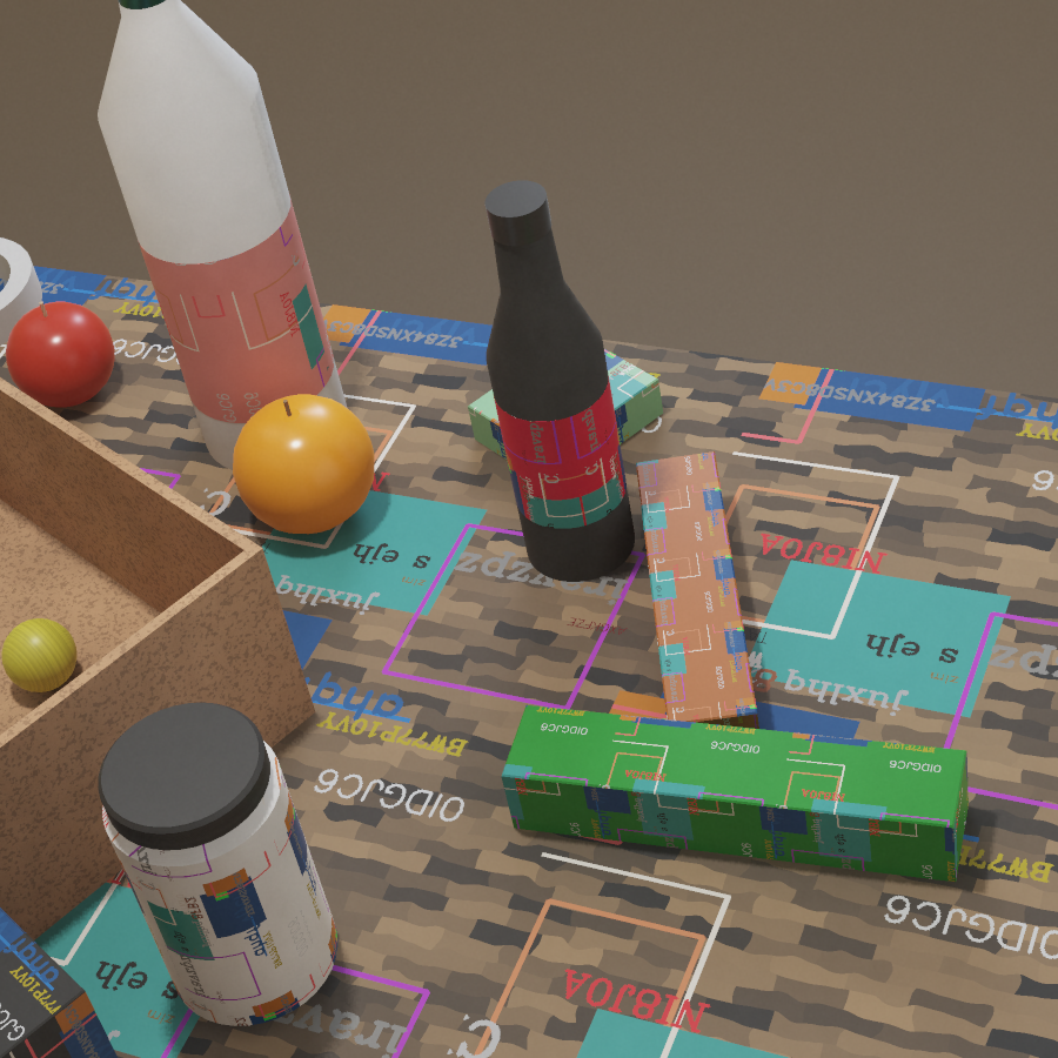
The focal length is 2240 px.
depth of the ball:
47 in.
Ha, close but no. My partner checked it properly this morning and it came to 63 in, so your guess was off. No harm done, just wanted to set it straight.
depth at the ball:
63 in.
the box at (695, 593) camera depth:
60 in.
